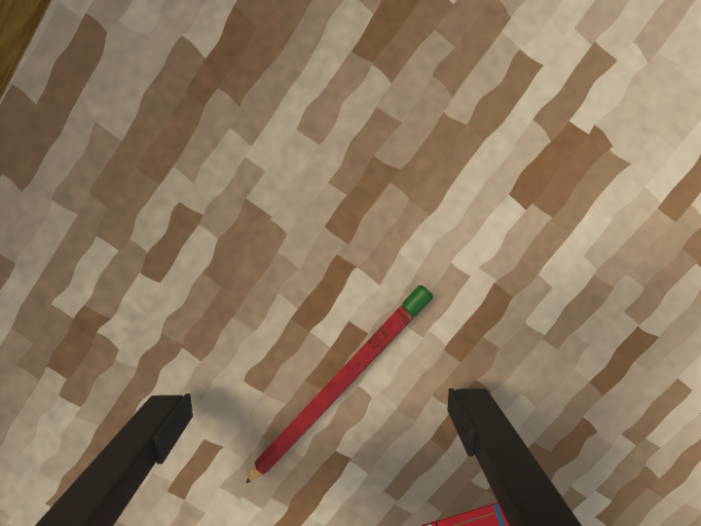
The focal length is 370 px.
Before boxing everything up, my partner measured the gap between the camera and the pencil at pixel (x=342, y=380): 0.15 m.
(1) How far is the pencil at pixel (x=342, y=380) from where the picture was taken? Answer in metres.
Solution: It's 0.15 m.
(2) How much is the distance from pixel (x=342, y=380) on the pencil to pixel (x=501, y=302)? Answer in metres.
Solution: Straight line: 0.07 m.
